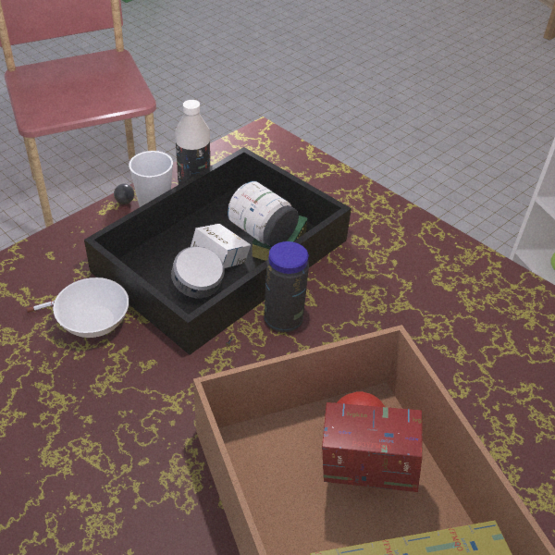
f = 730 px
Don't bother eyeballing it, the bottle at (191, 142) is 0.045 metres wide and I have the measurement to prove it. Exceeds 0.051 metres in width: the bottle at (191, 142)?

no

